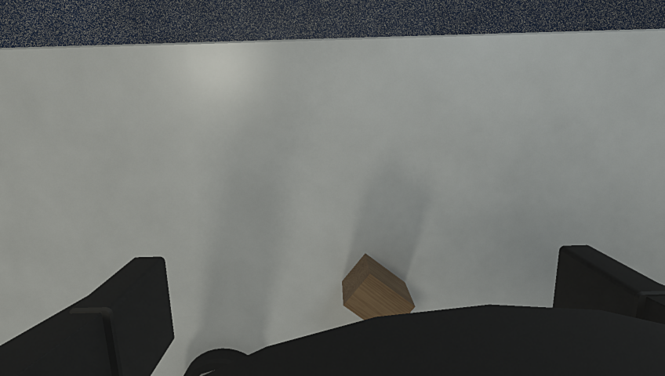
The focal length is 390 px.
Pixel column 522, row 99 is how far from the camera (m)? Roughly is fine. about 0.36 m
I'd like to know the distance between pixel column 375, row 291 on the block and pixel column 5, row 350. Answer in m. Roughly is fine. about 0.3 m
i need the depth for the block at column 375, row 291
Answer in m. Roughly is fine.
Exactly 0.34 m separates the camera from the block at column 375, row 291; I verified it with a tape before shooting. 0.34 m
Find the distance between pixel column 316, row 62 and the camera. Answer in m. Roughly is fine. about 0.35 m
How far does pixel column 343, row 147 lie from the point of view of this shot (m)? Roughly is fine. about 0.36 m
